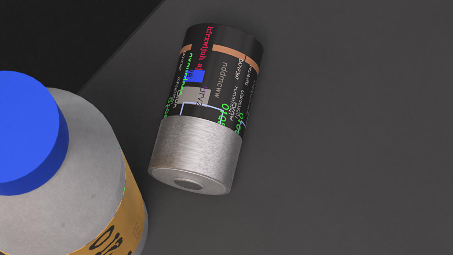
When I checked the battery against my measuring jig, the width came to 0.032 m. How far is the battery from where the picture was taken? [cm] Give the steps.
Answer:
Real size ≈ 3.2 cm, as given
Edges: (167, 98), (247, 118)
Size in the image = √((247 − 167)² + (118 − 98)²) = 82 px
Focal length ≈ 790 px
Distance = focal length × real size / size in the image = 790 × 3.2 / 82 = 30.8 cm
